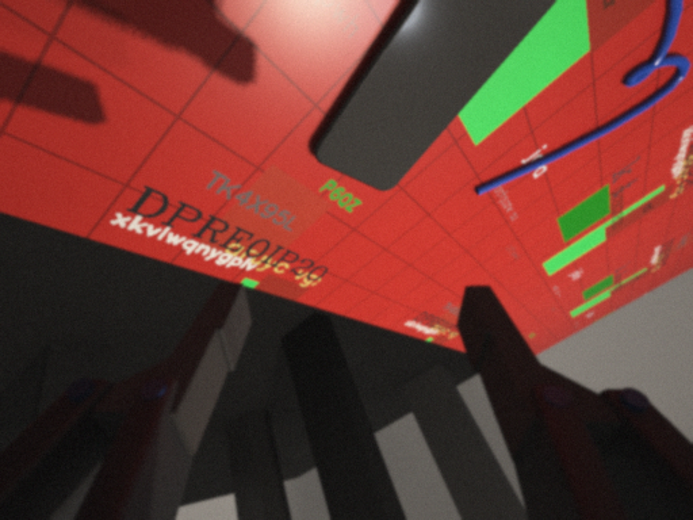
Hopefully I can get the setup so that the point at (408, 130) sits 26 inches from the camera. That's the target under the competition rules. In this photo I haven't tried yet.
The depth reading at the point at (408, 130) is 8 inches.
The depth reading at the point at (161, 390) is 2.7 inches.
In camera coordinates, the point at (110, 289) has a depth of 43.9 inches.
